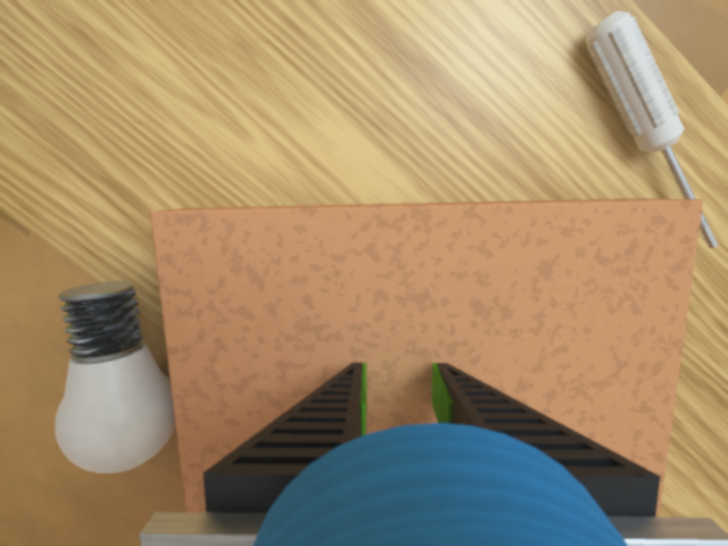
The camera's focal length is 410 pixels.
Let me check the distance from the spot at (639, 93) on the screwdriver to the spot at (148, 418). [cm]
22 cm

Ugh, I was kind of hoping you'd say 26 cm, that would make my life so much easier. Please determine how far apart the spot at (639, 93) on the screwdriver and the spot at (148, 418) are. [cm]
22 cm

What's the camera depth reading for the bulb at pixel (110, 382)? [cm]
15 cm

